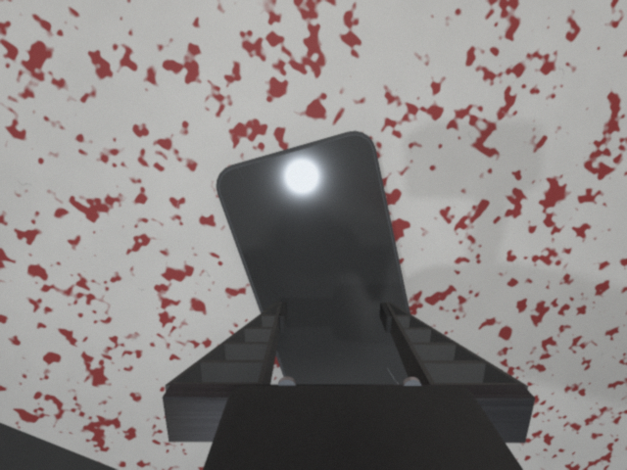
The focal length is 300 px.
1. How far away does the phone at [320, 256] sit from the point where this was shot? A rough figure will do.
15 cm.
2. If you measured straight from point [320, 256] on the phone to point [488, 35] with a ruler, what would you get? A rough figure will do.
12 cm.
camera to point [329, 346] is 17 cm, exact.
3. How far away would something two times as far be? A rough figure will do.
34 cm.
